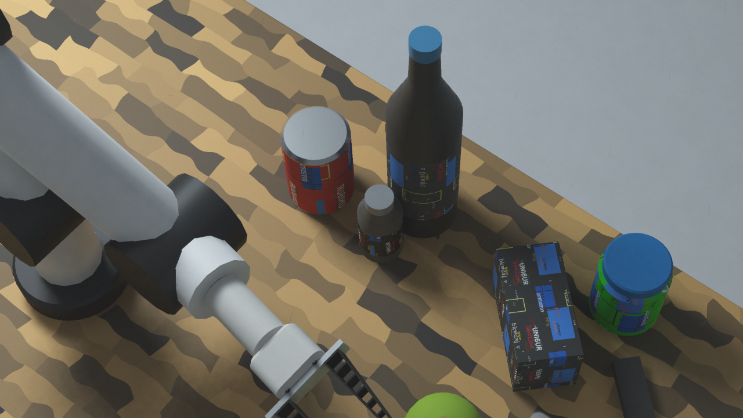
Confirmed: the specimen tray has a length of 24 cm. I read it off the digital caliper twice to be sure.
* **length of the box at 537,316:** 14 cm.
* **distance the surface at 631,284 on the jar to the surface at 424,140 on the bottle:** 24 cm.
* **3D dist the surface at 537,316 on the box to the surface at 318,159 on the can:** 27 cm.
